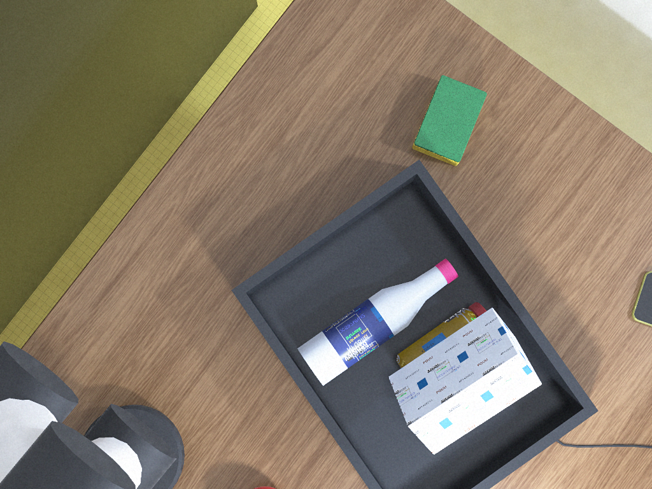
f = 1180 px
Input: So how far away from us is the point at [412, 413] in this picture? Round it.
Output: Approximately 145 cm.
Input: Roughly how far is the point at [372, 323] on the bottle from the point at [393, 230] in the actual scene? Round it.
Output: Approximately 15 cm.
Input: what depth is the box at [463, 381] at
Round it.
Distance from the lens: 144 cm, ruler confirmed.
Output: 144 cm.
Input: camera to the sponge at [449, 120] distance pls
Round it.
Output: Approximately 160 cm.
